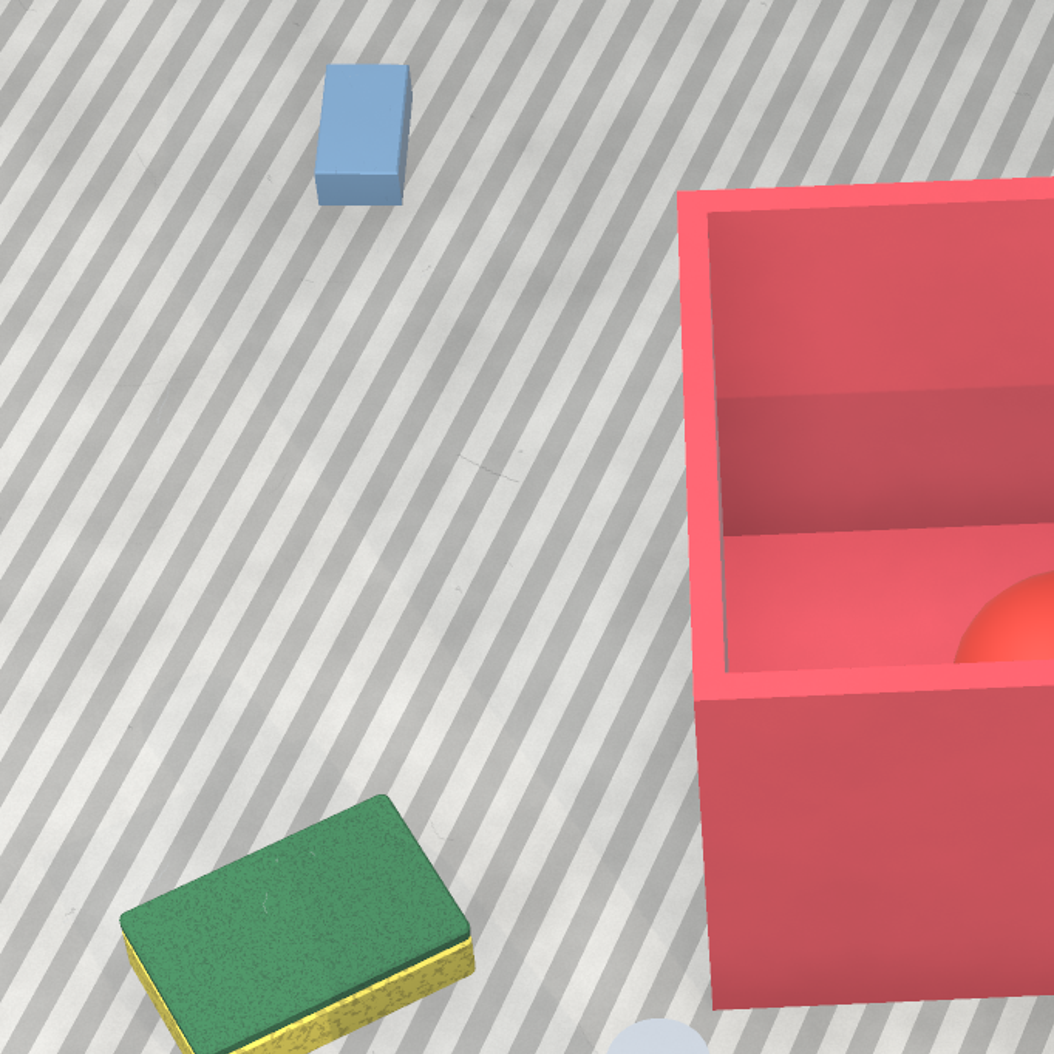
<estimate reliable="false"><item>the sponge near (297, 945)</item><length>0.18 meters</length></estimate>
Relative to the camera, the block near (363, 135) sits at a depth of 1.72 meters.
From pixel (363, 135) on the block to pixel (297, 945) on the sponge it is 0.36 meters.
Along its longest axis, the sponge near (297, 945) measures 0.1 meters.
